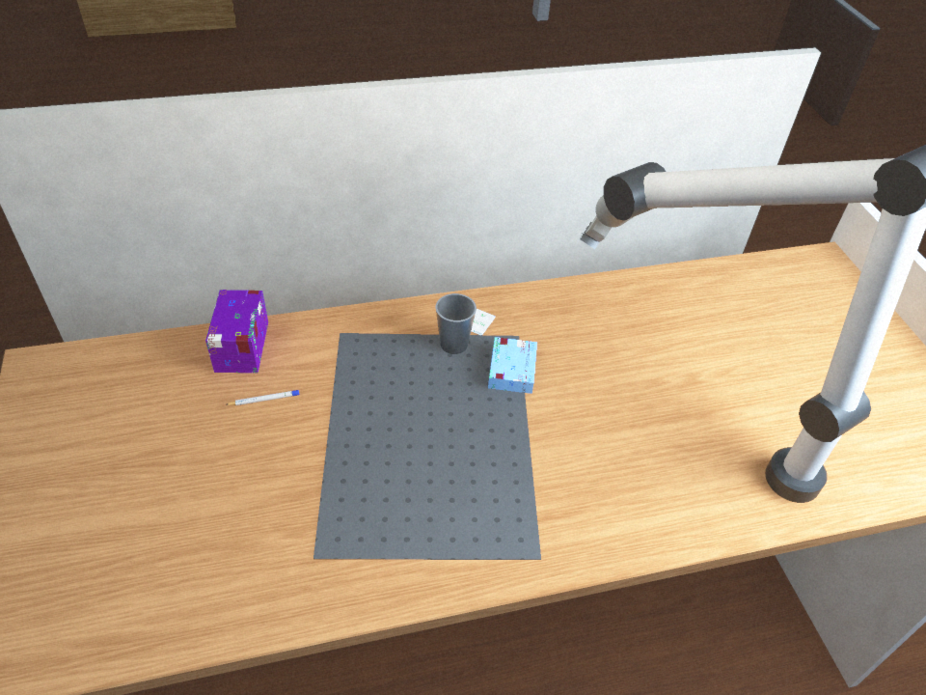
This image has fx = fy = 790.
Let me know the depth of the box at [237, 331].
Approx. 1.22 metres.

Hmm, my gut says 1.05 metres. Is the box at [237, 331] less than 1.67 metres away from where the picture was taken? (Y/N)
Y.

